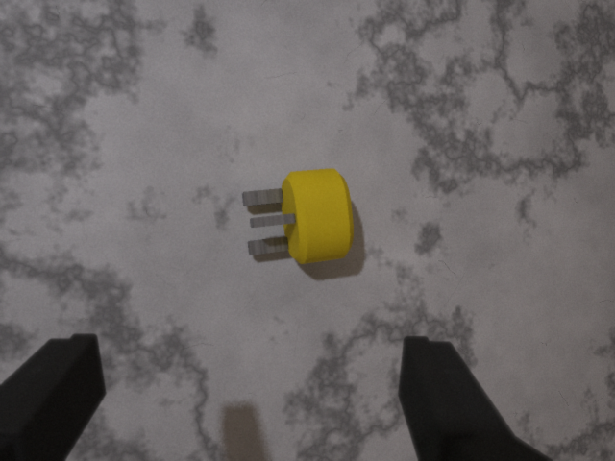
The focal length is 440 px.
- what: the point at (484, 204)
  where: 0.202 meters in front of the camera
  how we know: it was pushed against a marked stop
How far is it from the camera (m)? 0.202 meters
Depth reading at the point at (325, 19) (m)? 0.182 meters
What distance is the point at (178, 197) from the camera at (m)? 0.167 meters
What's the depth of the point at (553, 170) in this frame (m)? 0.212 meters
